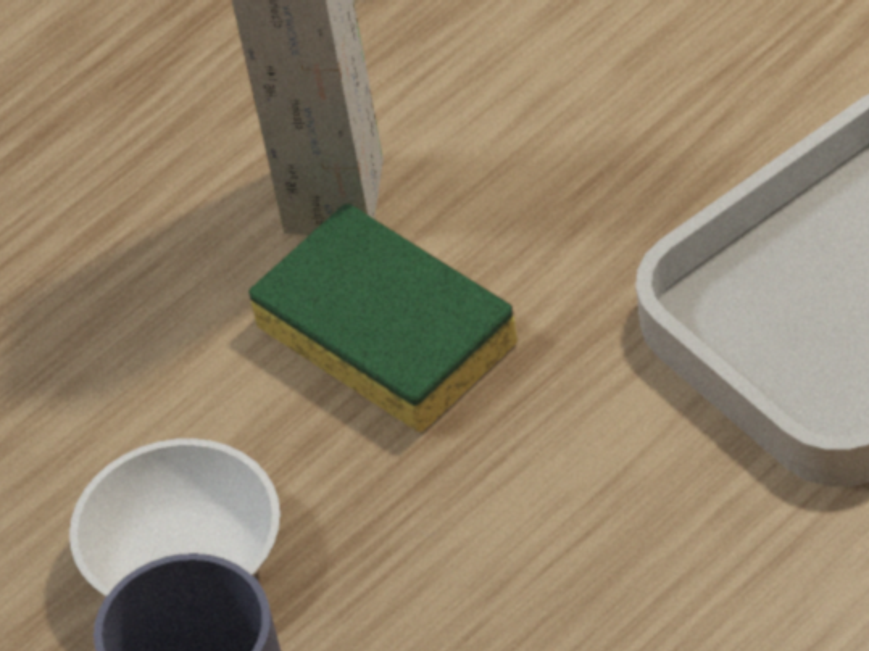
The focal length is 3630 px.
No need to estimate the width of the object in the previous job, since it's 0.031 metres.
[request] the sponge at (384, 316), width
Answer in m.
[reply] roughly 0.07m
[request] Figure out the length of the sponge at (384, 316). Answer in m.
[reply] Around 0.1m long.
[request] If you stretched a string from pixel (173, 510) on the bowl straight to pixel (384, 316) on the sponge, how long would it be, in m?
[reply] Somewhere around 0.12m.
